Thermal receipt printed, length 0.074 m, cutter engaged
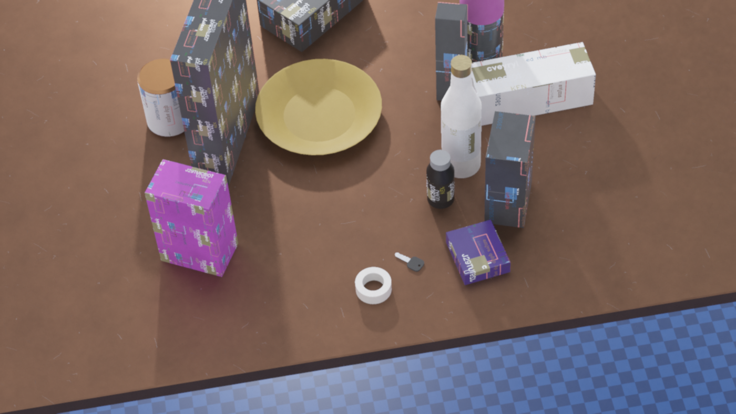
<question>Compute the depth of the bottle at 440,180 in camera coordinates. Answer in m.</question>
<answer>2.5</answer>
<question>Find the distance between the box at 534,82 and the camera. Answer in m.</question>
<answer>2.61</answer>
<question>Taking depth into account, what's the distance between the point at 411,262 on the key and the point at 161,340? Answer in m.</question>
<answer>0.39</answer>
